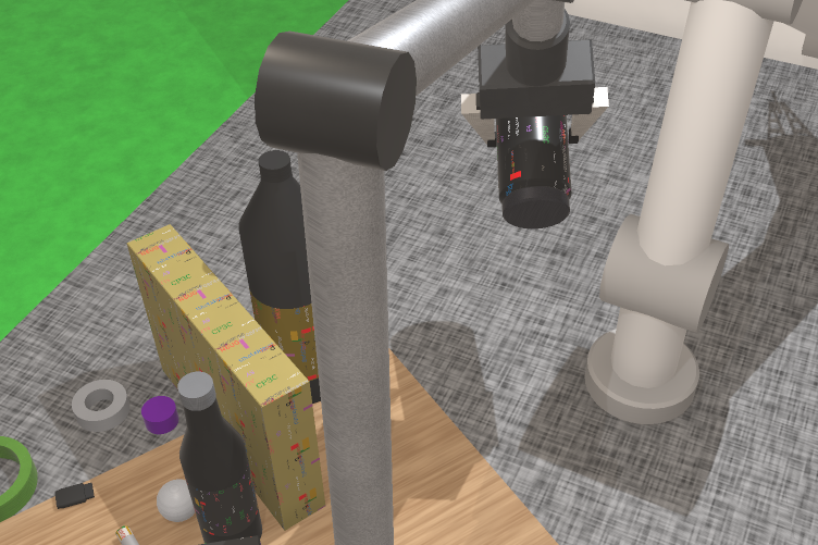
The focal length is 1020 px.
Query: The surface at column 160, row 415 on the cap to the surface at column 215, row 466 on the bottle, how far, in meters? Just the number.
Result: 0.228
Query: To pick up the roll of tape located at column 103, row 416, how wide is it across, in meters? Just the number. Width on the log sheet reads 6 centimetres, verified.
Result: 0.06
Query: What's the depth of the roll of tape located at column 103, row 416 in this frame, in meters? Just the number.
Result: 1.17
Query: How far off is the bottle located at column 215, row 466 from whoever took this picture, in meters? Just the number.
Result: 0.956
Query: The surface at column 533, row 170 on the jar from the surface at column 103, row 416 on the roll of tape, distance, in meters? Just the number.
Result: 0.567
